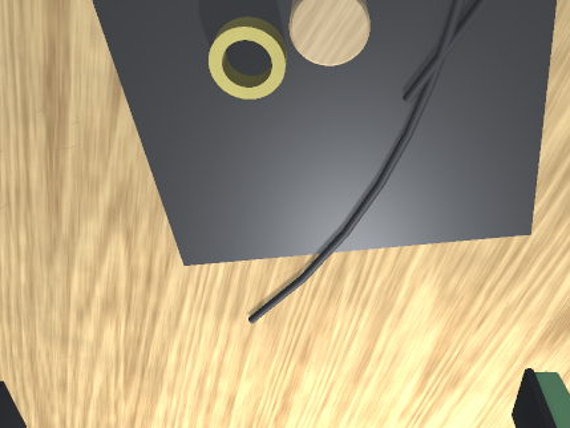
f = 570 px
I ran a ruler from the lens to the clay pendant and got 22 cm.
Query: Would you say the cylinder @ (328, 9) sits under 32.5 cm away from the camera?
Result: Yes.
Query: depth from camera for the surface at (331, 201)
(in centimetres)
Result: 44.1 cm.
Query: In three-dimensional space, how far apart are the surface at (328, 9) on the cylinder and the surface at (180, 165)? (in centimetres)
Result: 19.5 cm.
